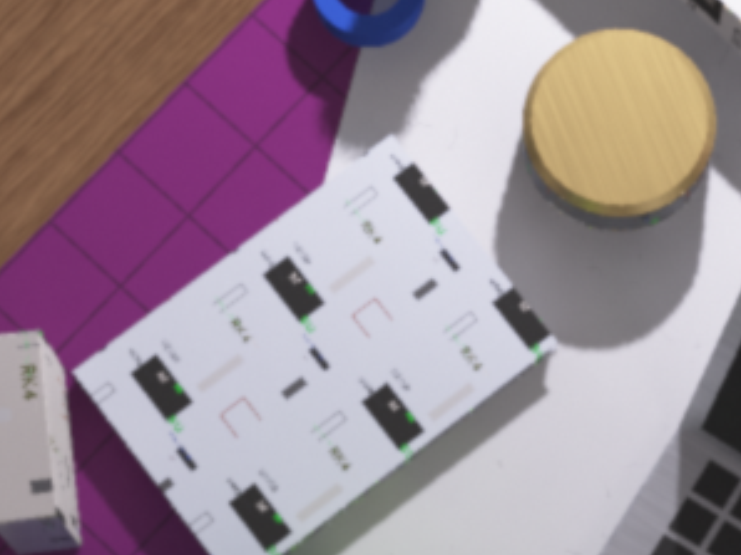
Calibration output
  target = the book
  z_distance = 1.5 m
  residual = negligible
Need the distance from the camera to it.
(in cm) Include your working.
Distance ~ 150.0 cm (as stated)
So the depth is 150.0 cm.
